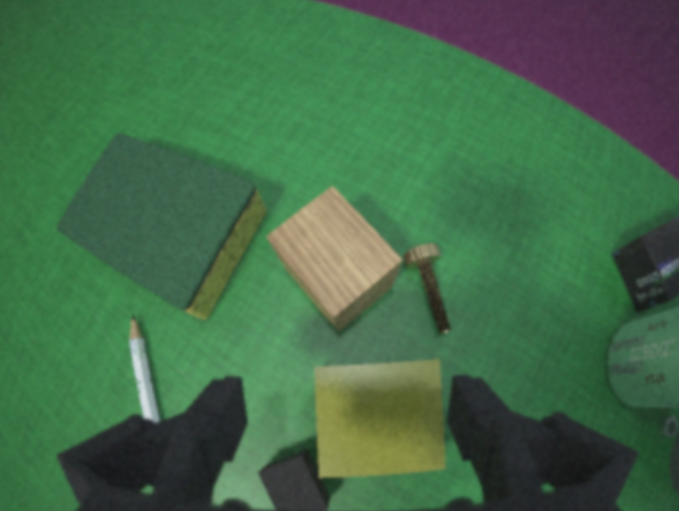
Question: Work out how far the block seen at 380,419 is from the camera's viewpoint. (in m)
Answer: 0.155 m

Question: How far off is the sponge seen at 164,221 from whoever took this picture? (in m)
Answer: 0.186 m

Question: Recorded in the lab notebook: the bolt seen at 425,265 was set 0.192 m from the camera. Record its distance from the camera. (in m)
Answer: 0.192 m

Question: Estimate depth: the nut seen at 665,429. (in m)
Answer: 0.156 m

